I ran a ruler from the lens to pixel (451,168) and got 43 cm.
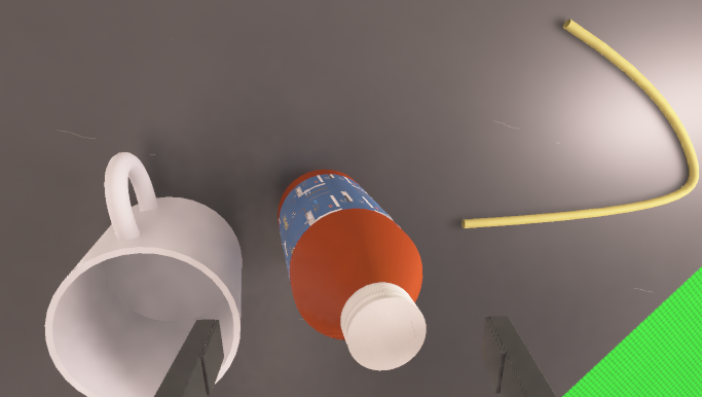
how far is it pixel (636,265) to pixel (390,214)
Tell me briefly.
It comes to 28 cm.
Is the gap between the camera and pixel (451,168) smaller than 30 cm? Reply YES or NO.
NO.
